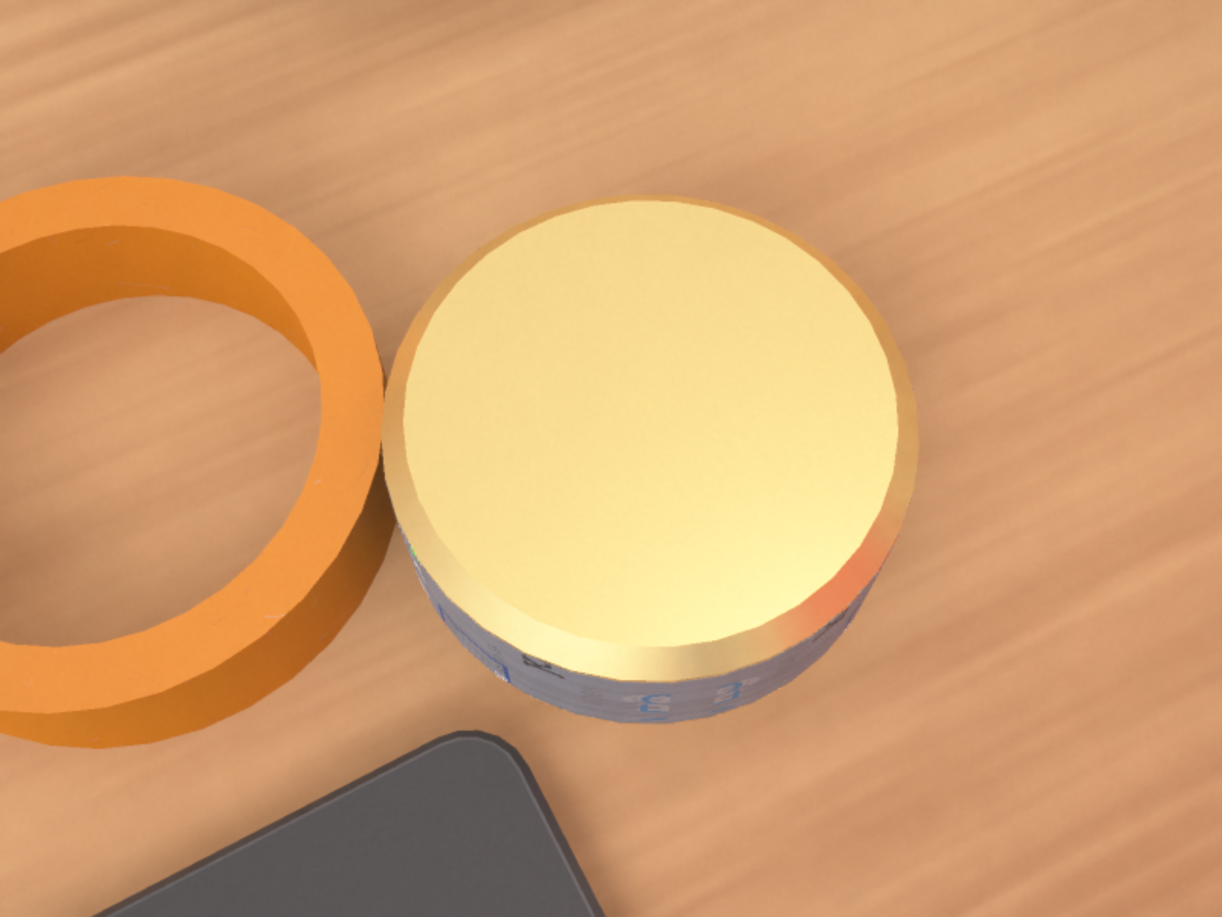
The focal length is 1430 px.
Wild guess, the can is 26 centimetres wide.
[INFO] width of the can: 8 centimetres
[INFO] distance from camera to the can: 22 centimetres
